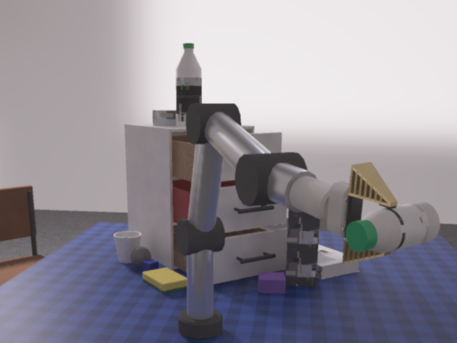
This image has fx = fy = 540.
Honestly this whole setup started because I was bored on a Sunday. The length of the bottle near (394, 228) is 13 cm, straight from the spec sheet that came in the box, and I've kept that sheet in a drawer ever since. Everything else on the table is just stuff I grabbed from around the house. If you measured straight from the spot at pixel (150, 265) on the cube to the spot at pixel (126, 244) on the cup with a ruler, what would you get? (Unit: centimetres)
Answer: 16.6 centimetres
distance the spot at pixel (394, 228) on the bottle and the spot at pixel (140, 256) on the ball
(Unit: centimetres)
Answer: 135.8 centimetres
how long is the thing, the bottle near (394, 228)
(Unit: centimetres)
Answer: 13 centimetres
